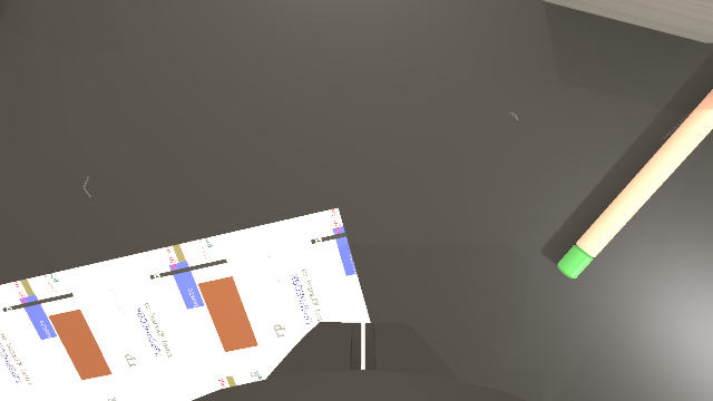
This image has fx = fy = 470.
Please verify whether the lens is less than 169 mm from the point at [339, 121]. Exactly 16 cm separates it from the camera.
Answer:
yes
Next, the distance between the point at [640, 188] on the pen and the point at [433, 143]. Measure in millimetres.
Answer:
69
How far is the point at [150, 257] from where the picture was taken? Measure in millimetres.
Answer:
180
